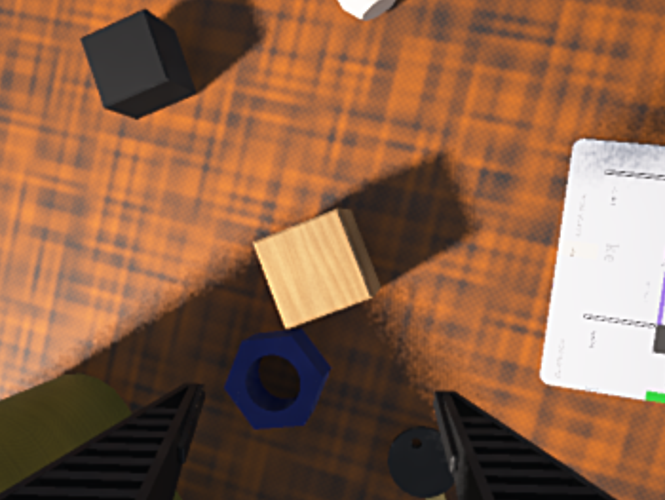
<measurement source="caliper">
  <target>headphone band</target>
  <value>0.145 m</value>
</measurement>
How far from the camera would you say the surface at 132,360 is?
Roughly 0.253 m

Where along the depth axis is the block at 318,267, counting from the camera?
Roughly 0.207 m

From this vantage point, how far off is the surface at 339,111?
Roughly 0.235 m

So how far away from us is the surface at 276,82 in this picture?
Roughly 0.239 m

